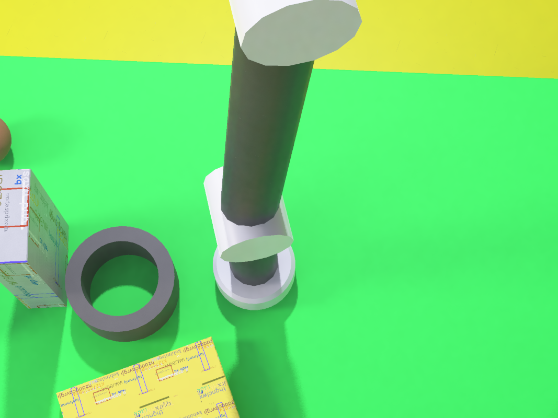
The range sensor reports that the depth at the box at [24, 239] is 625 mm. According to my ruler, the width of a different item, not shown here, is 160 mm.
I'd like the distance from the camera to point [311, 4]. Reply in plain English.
The depth is 345 mm.

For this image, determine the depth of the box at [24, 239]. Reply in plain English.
That's given as 625 mm.

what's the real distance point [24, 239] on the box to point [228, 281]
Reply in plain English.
Straight line: 156 mm.

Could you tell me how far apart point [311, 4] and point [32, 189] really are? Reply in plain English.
Straight line: 350 mm.

